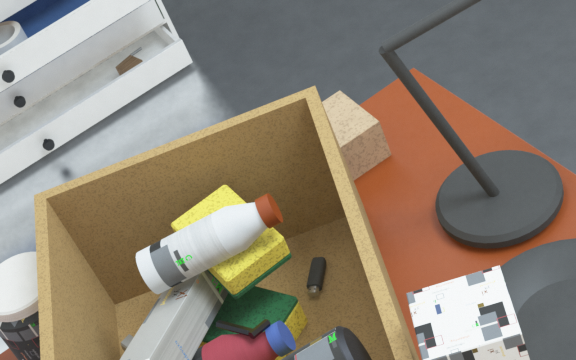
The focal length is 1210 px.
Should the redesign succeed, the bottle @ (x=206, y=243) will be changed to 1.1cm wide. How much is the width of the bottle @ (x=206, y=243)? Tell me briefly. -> About 4.3cm across.
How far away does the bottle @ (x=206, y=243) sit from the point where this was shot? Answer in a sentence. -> It's roughly 110.1cm from the lens.
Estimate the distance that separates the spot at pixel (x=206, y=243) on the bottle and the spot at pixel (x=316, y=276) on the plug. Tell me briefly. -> 16.1cm
